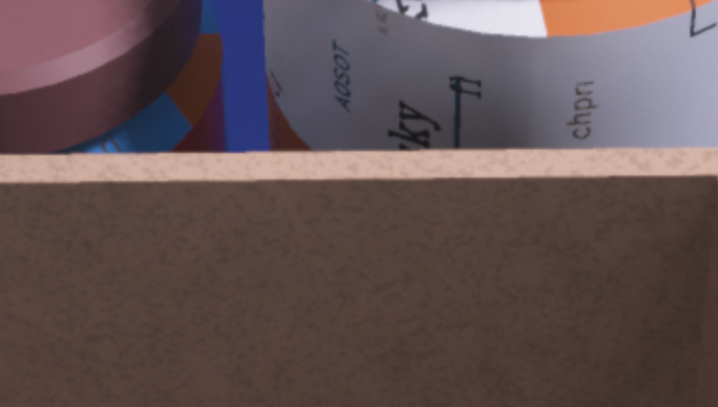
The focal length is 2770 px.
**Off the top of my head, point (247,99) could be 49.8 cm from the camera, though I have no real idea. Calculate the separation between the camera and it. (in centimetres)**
I'd say 49.3 cm.

